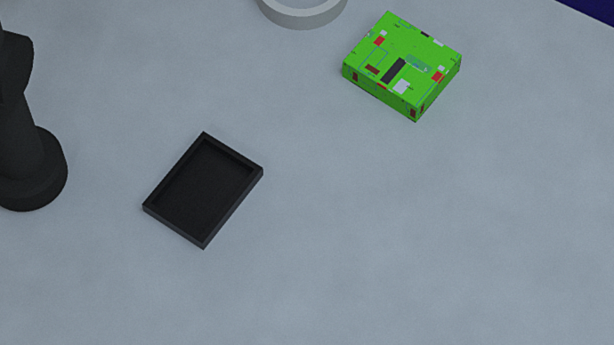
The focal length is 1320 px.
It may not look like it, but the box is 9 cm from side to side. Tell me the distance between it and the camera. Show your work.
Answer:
Physical span ≈ 9.0 cm (your figure)
Endpoints: (361, 40), (441, 91)
Apparent span = sqrt((441 - 361)^2 + (91 - 40)^2) = 95 px
Distance = focal length * physical span / apparent span = 1320 * 9.0 / 95 = 125.1 cm
